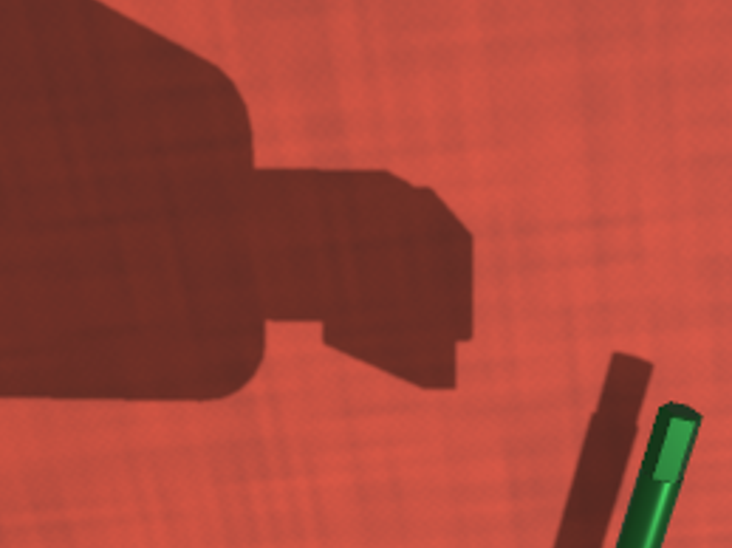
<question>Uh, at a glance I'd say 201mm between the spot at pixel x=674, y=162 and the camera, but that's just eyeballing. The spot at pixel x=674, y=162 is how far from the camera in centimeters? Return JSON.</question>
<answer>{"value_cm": 17.2}</answer>
